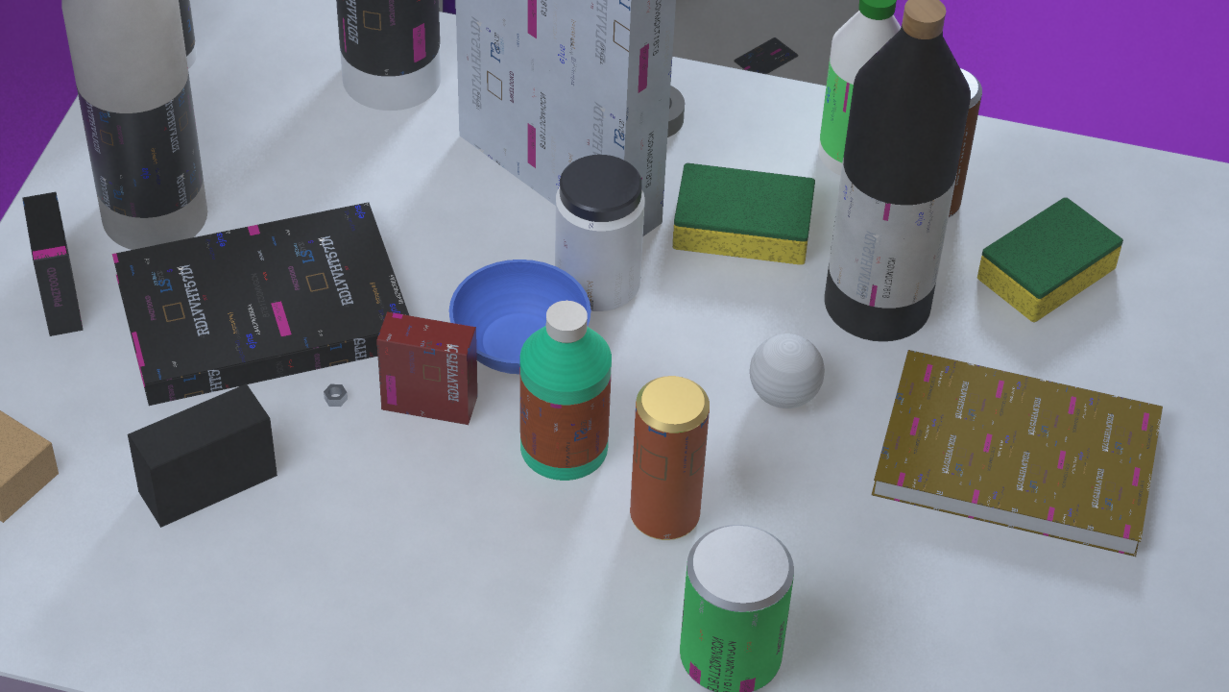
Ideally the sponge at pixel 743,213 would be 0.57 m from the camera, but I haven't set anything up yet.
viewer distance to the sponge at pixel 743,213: 1.97 m.
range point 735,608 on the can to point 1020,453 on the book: 0.33 m.
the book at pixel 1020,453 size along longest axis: 0.2 m.
